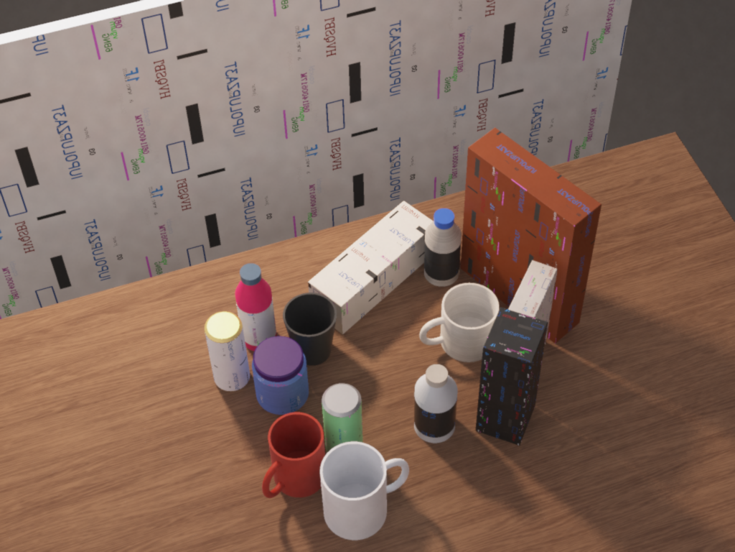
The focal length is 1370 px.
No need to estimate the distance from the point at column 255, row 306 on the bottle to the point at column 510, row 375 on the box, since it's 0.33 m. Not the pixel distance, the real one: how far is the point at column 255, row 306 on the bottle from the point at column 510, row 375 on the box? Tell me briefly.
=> 0.33 m, going by the figure you gave.
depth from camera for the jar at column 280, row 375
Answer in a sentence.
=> The camera is 1.61 m from the jar at column 280, row 375.
